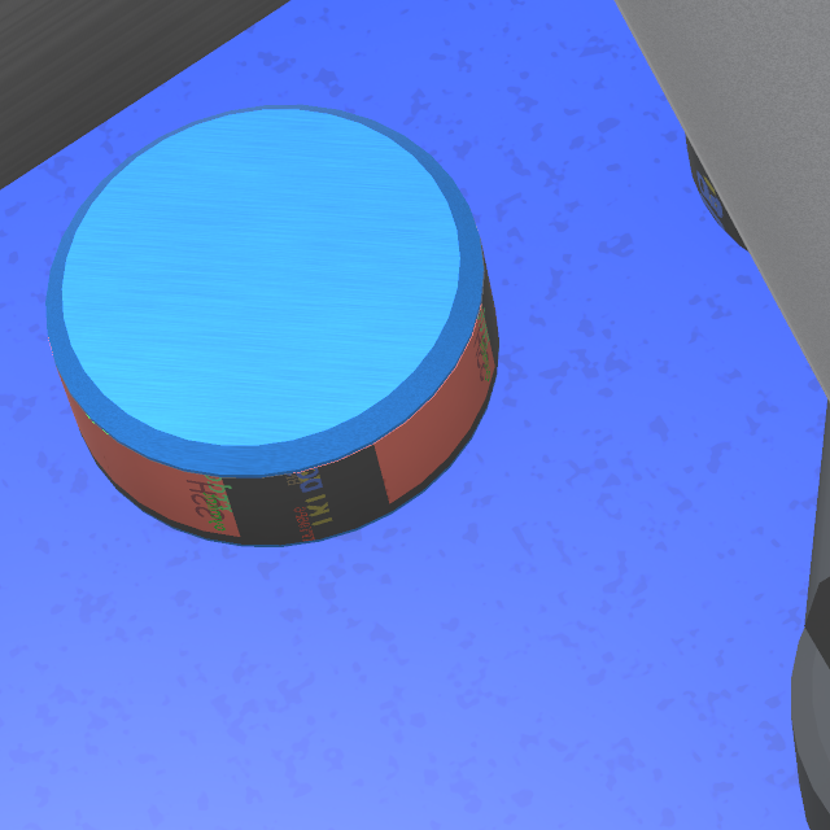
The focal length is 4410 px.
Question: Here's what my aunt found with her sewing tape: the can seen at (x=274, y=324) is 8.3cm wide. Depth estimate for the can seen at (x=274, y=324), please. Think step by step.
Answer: True size ≈ 8.3 cm (your figure)
Edges: (65, 388), (485, 263)
Size in the image = √((485 − 65)² + (388 − 263)²) = 438 px
Depth = focal length × true size / size in the image = 4410 × 8.3 / 438 = 83.6 cm
